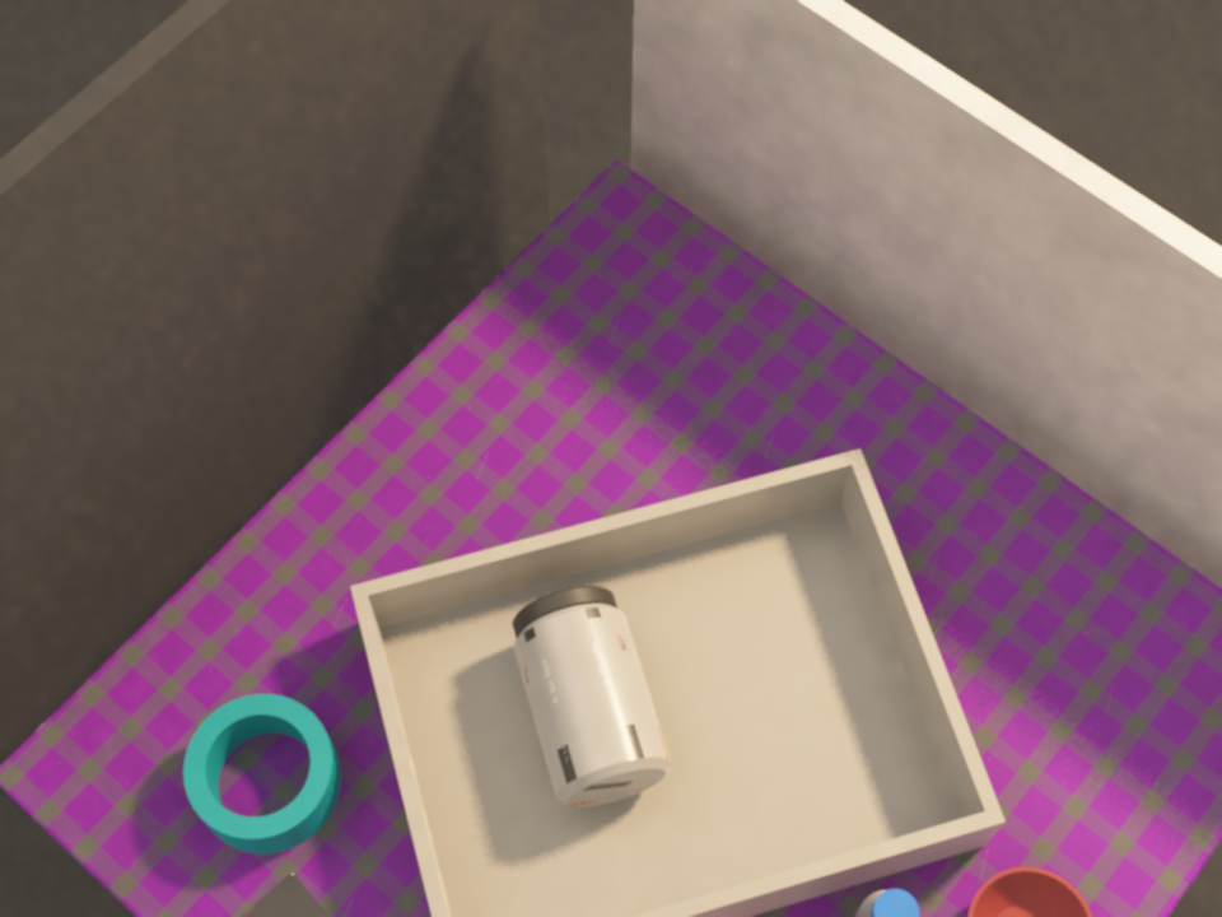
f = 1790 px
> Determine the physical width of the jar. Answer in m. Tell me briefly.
0.08 m
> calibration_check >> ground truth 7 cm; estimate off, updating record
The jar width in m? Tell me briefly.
0.07 m wide.
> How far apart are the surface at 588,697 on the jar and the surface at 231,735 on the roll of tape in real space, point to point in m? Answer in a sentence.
It comes to 0.23 m.
